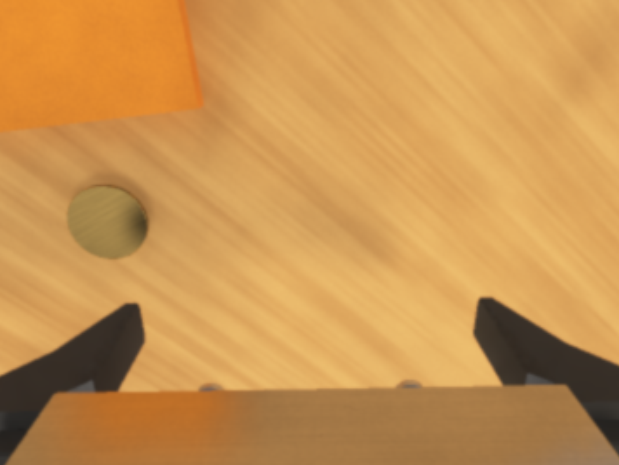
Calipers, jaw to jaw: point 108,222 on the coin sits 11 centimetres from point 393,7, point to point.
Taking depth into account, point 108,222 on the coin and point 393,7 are 11 centimetres apart.
